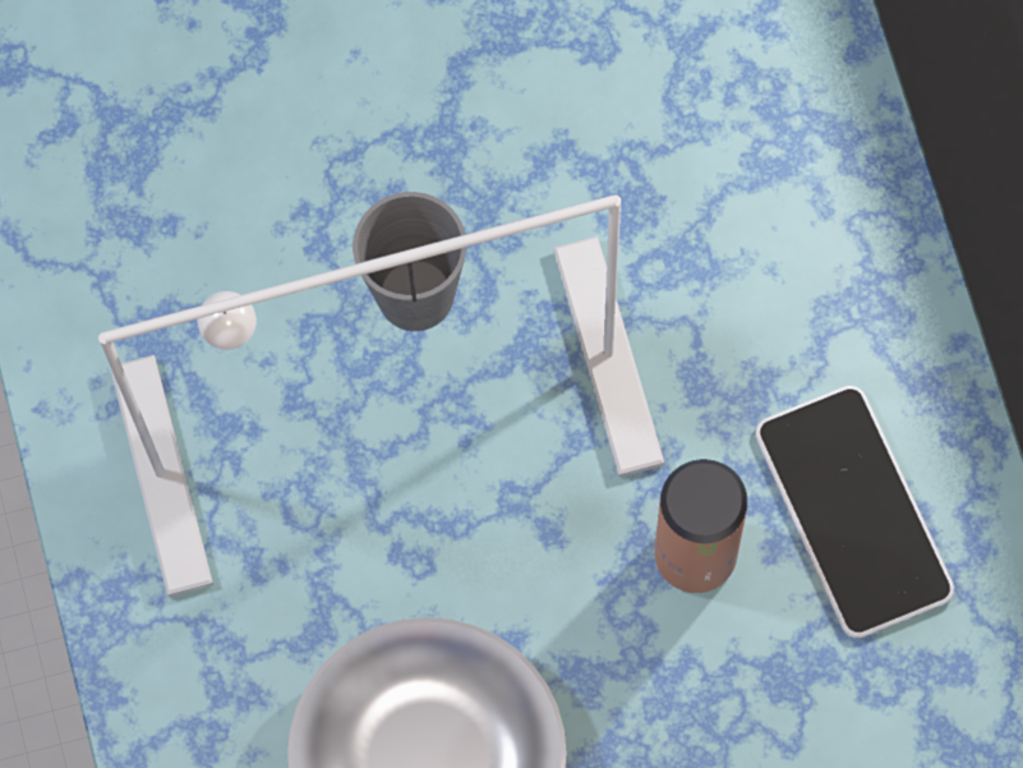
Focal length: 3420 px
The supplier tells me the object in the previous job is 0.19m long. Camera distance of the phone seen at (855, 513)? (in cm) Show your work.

Actual size ≈ 7.5 cm
Edge pixels: (800, 536), (907, 487)
Size in pixels = √((907 − 800)² + (536 − 487)²) = 118 px
Depth = focal length × actual size / size in pixels = 3420 × 7.5 / 118 = 217.4 cm
